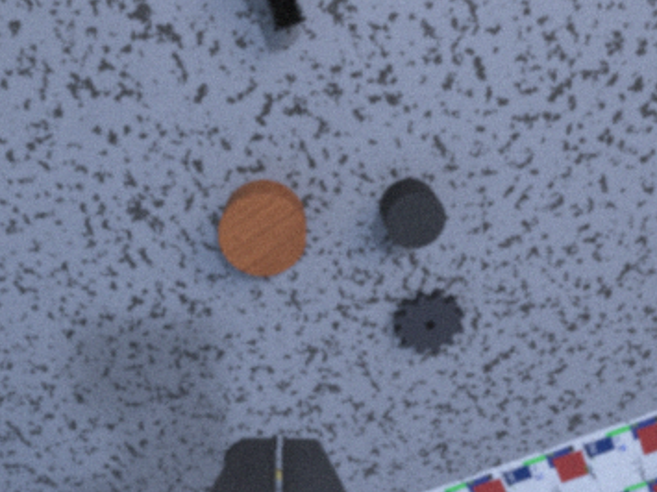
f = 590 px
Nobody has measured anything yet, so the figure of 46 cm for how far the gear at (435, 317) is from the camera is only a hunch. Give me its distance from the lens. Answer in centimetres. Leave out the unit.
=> 34.6
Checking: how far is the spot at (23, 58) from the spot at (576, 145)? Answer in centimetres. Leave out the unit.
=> 28
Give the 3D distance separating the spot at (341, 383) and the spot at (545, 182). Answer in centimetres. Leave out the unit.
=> 16.9
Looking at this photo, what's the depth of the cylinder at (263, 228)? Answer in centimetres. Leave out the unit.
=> 30
